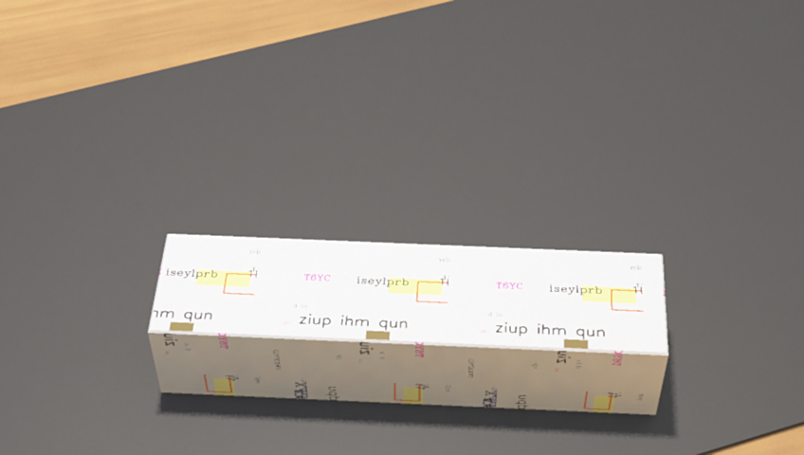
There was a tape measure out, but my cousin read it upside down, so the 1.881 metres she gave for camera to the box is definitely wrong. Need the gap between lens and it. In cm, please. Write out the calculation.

True size ≈ 5.9 cm
Edges: (405, 401), (412, 244)
Size in the image = √((412 − 405)² + (401 − 244)²) = 157 px
Focal length ≈ 1590 px
Distance from the camera = focal length × true size / size in the image = 1590 × 5.9 / 157 = 59.8 cm
